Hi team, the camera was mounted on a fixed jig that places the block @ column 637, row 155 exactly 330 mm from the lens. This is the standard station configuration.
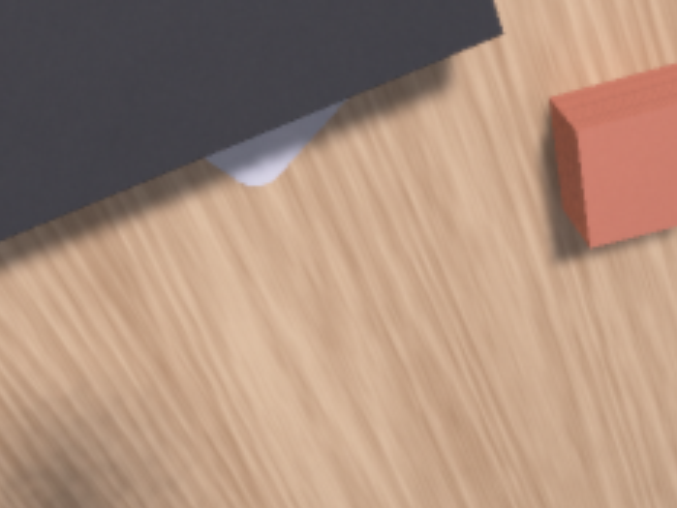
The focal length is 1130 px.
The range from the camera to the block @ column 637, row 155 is 330 mm.
